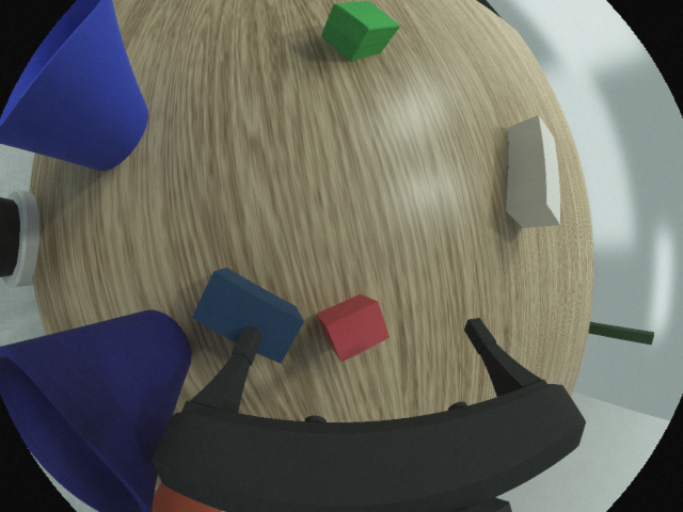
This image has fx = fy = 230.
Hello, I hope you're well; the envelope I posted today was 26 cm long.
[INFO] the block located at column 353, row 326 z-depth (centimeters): 12.5
